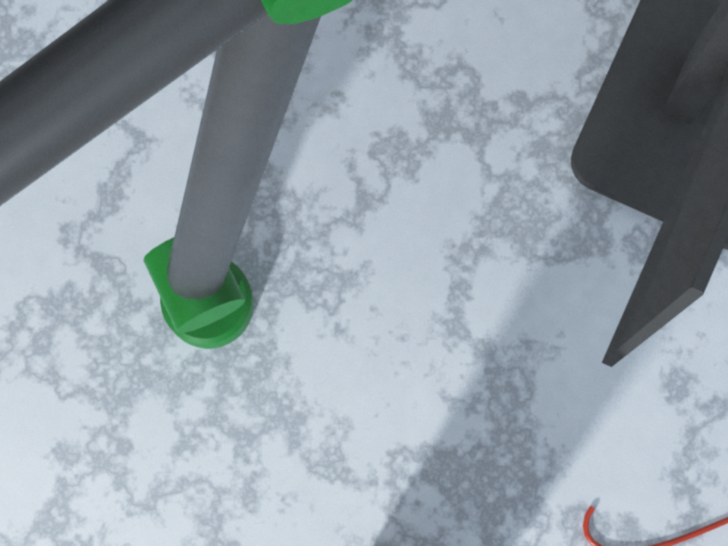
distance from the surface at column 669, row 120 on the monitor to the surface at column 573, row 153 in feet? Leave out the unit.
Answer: 0.3
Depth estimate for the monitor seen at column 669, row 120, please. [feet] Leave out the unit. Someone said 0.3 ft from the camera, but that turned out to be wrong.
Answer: 4.3
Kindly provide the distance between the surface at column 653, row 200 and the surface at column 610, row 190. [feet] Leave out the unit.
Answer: 0.1
